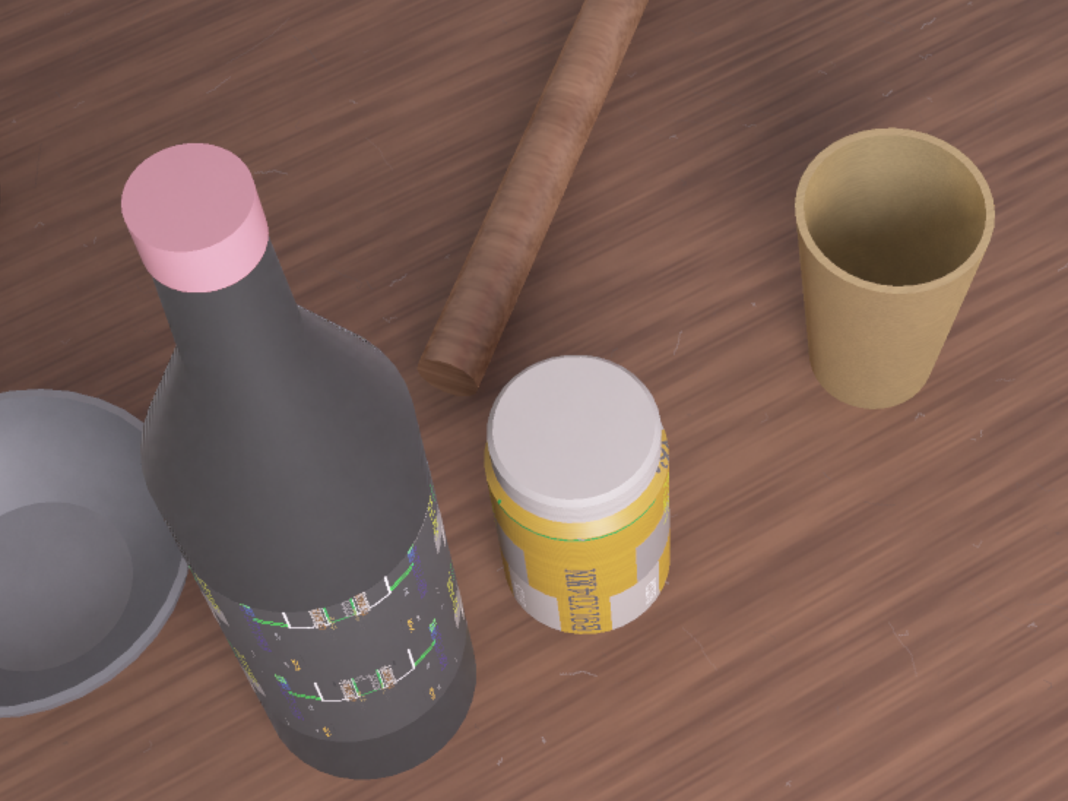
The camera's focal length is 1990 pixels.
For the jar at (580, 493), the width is 5.9cm.
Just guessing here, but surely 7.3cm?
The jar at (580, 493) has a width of 5.9cm.
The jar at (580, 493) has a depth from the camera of 63.4cm.
